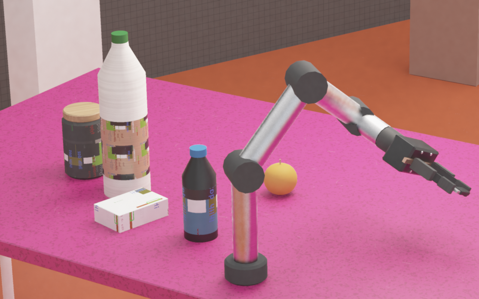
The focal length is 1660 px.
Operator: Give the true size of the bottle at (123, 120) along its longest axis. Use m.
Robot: 0.3 m.
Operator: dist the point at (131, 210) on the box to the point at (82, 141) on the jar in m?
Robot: 0.25 m.
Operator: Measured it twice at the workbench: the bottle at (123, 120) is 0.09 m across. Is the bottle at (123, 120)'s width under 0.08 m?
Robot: No.
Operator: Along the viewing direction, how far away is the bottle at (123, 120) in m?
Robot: 3.16 m.
